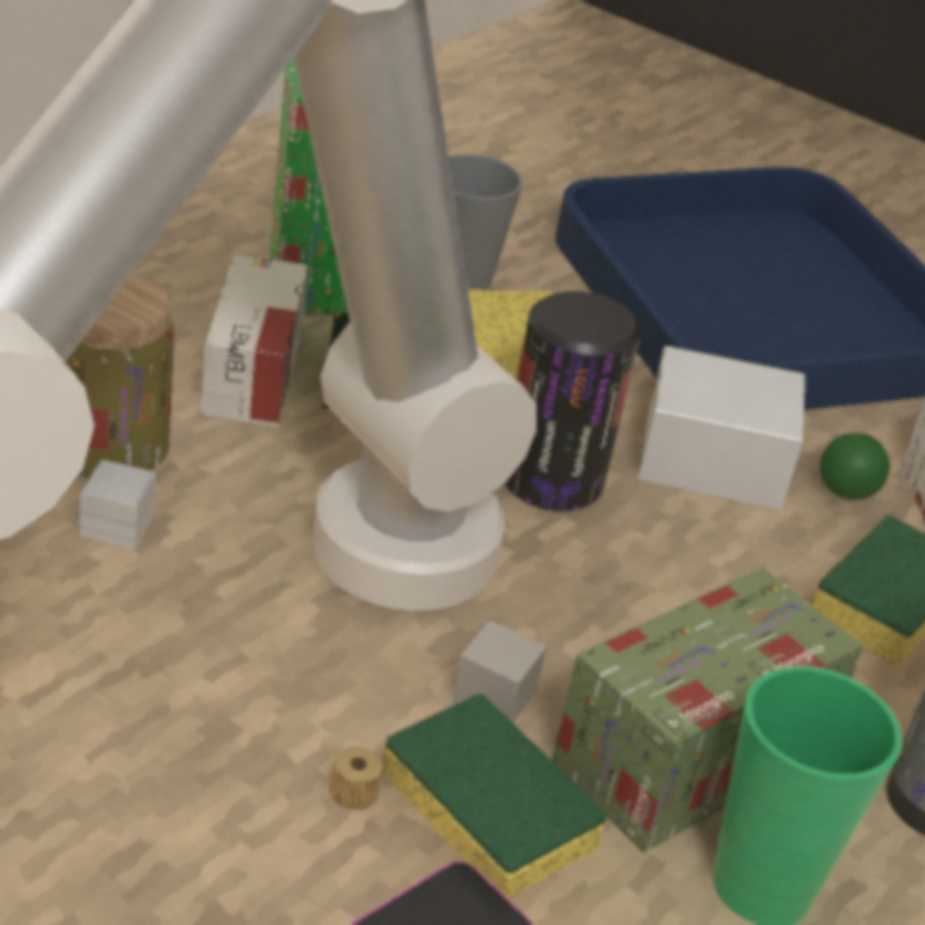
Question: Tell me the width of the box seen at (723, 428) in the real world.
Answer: 0.091 m

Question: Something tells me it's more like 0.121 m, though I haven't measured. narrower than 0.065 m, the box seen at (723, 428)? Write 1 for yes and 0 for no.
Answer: 0

